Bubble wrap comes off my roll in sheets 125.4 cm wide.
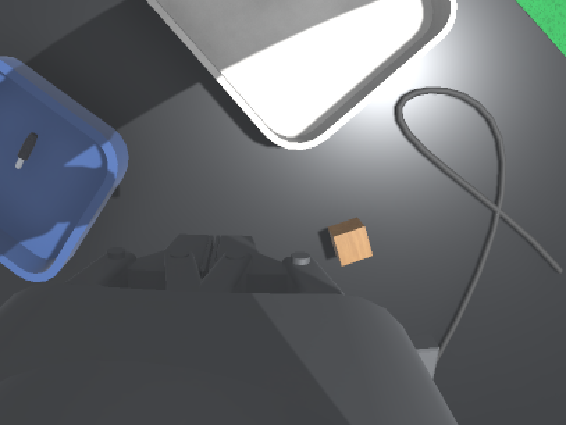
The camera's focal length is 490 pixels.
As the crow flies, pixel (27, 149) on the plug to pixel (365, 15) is 30.5 cm.
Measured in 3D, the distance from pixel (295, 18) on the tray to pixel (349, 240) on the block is 18.7 cm.
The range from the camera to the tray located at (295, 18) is 37.6 cm.
